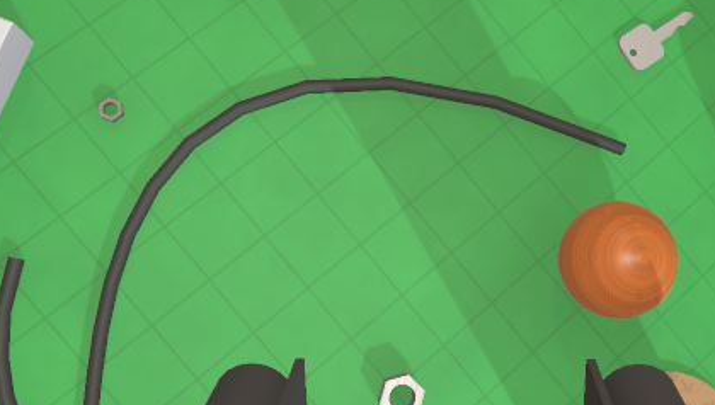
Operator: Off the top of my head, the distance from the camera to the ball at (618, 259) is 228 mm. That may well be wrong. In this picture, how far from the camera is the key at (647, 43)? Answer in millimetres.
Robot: 397 mm, roughly.
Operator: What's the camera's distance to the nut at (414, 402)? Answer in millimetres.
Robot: 361 mm or so.
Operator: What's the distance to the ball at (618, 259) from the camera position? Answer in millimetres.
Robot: 330 mm, roughly.
